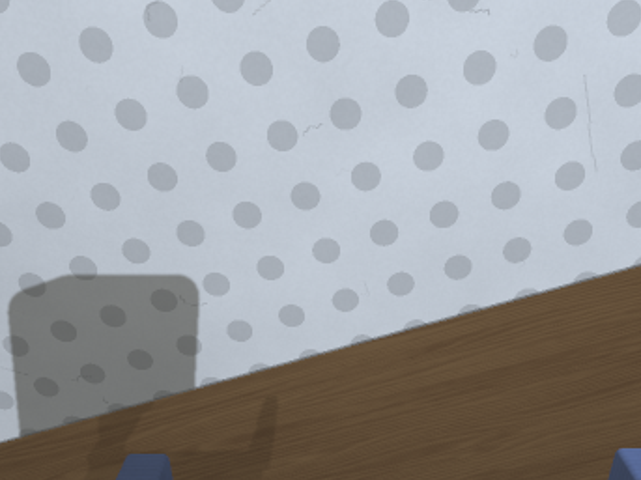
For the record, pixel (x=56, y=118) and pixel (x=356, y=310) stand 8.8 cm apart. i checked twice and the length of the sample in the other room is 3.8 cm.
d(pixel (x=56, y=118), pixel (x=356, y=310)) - 8.8 cm
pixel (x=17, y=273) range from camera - 15.4 cm
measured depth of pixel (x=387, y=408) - 103.5 cm
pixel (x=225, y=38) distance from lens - 12.8 cm
